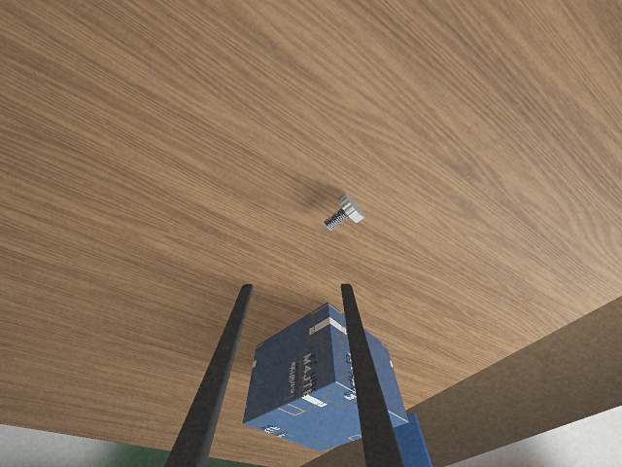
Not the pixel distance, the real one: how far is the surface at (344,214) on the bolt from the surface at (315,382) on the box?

about 0.176 metres

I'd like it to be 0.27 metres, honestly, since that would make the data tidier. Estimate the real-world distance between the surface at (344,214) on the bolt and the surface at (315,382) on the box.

about 0.176 metres

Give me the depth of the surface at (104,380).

about 0.427 metres

